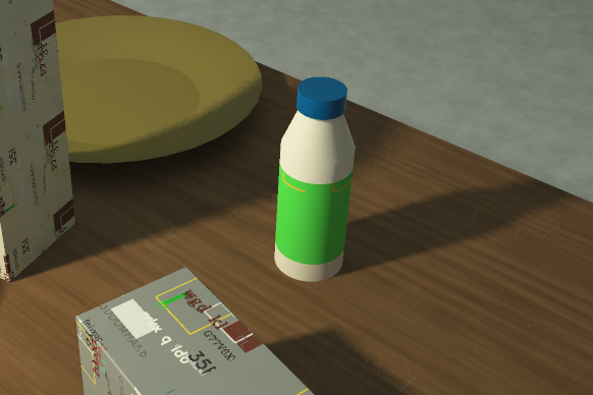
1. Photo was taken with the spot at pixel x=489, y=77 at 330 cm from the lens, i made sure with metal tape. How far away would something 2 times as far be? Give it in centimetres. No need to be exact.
660 cm
